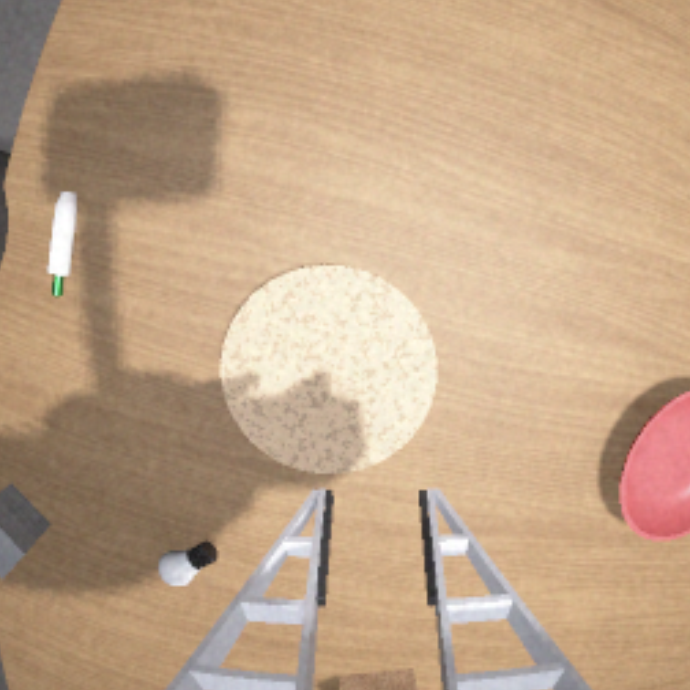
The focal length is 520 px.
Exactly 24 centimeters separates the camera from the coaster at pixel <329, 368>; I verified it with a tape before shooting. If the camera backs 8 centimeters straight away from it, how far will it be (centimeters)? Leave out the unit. 32
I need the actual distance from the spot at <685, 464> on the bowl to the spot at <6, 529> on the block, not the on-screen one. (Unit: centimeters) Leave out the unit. 38
